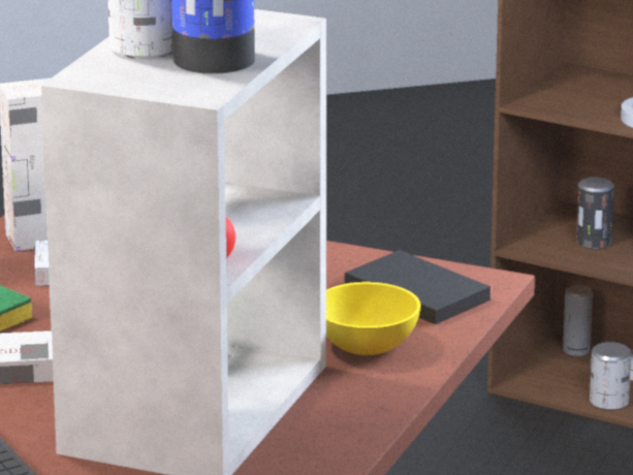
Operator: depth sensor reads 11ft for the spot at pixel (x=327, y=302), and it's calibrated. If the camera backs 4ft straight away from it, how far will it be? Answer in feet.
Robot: 15
